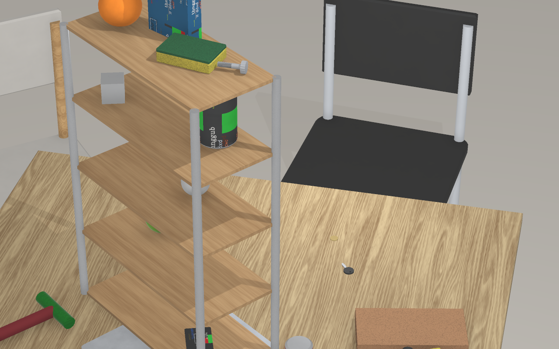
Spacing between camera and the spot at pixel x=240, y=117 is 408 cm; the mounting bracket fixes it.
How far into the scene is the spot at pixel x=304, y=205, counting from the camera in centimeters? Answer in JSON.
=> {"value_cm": 274}
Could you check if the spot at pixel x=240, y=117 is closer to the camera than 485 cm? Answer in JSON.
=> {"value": true}
